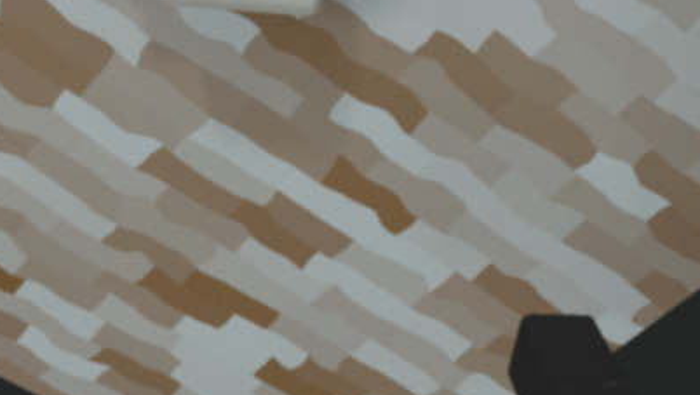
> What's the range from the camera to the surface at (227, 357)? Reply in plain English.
It's roughly 34.7 centimeters from the lens.
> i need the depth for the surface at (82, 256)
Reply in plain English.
Roughly 31.1 centimeters.
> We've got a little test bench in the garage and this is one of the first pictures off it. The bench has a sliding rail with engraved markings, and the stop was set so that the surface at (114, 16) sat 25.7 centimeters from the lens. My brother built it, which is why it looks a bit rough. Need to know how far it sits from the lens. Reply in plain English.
The depth is 25.7 centimeters.
